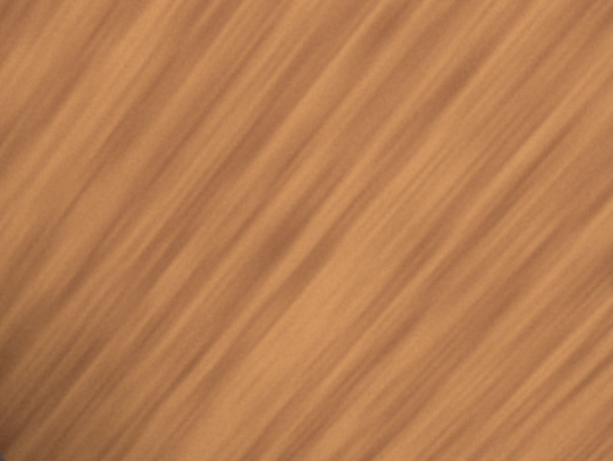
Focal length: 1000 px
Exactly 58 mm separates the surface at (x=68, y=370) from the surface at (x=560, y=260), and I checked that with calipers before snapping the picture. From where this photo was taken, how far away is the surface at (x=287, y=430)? The depth is 123 mm.
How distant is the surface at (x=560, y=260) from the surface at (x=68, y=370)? I'll go with the given 58 mm.
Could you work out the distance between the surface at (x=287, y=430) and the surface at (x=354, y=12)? 51 mm
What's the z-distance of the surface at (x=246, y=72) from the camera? Depth: 104 mm.
